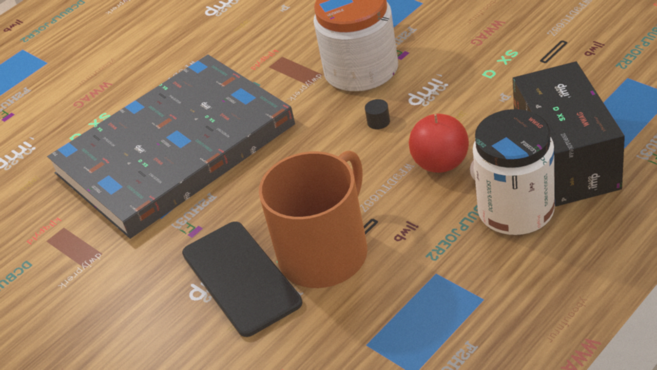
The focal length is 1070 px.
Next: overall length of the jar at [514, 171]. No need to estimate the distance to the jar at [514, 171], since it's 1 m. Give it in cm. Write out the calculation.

Distance ≈ 100.0 cm (given)
Opposite edges: (512, 109), (515, 234)
Size in pixels = √((515 − 512)² + (234 − 109)²) = 125 px
Actual size = distance × size in pixels / focal length = 100.0 × 125 / 1070 = 11.7 cm
